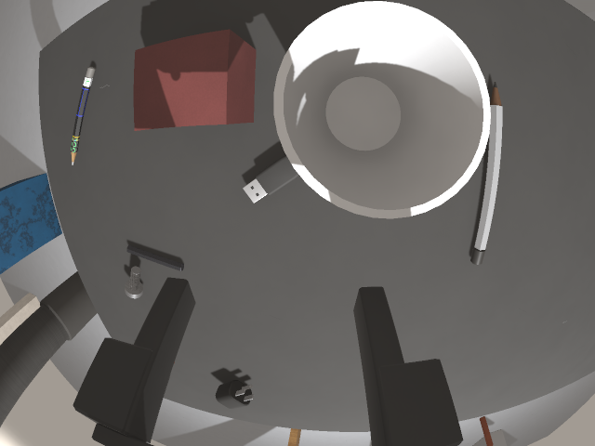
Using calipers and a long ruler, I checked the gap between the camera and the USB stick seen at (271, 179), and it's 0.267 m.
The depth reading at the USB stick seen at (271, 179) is 0.267 m.
